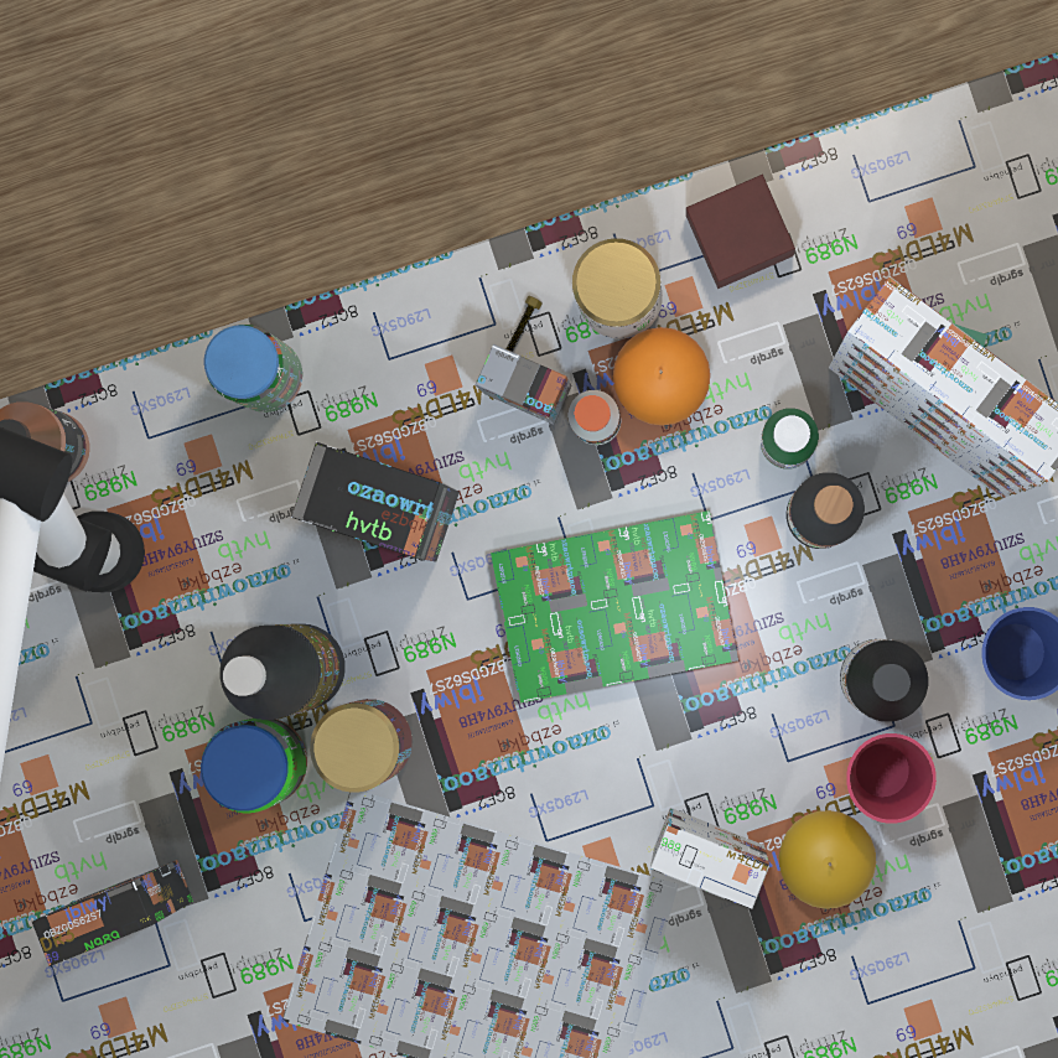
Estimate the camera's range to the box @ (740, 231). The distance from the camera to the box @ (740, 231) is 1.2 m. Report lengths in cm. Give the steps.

Distance from the camera ≈ 120.0 cm (from the question)
There's nothing to calculate: the depth is 120.0 cm.
